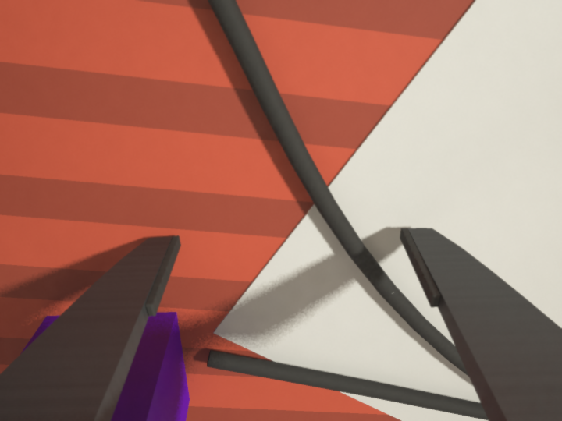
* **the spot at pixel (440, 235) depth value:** 13 centimeters
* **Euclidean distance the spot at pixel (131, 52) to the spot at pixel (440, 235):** 11 centimeters
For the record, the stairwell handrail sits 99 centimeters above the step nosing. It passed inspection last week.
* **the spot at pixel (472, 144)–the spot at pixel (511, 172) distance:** 2 centimeters
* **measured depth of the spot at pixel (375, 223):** 14 centimeters
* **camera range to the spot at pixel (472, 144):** 13 centimeters
